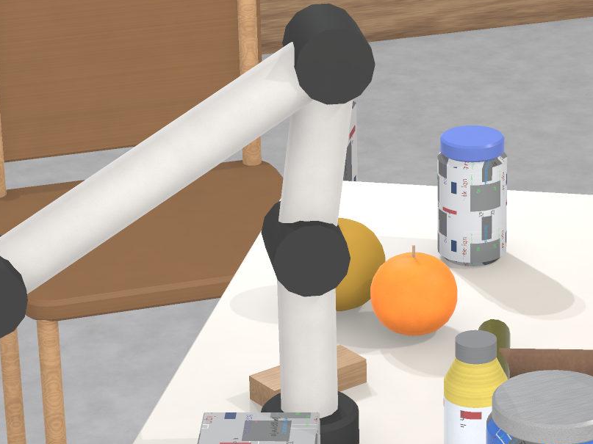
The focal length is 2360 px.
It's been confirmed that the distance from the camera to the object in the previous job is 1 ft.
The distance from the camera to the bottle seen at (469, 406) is 6 ft.
